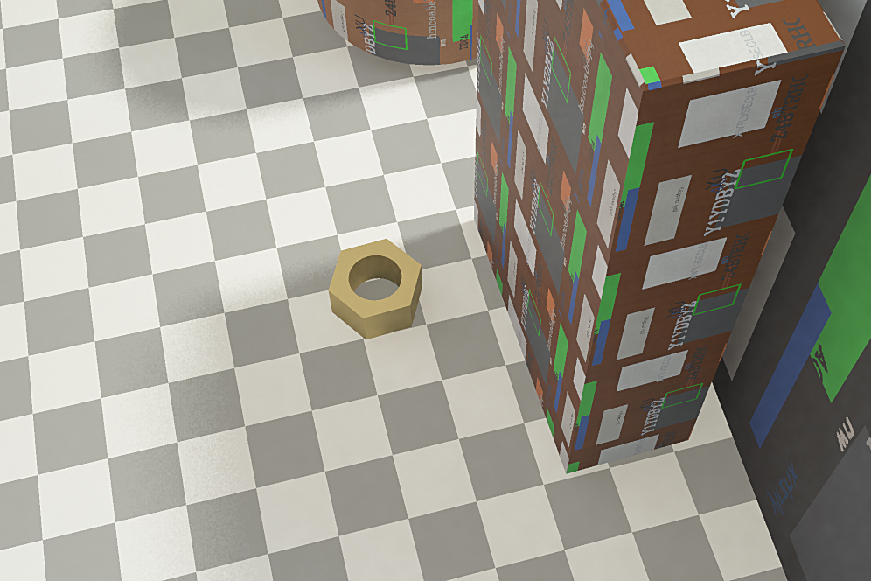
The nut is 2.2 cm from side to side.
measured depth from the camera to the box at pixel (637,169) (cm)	17.4
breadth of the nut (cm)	2.2
